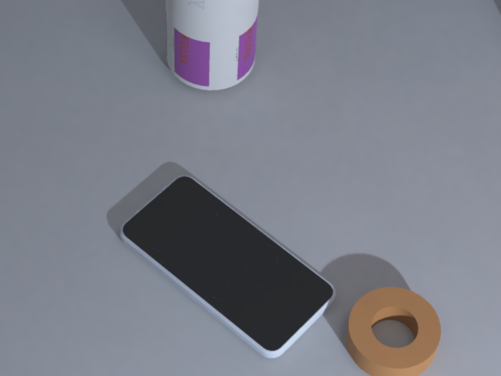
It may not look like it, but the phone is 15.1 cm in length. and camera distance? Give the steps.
Physical size = 15.1 cm (your figure)
Opposite edges: (149, 200), (307, 328)
Size in pixels = sqrt((307 - 149)**2 + (328 - 200)**2) = 203 px
Focal length ~ 1390 px
Distance from the camera = focal length * physical size / size in pixels = 1390 * 15.1 / 203 = 103.4 cm
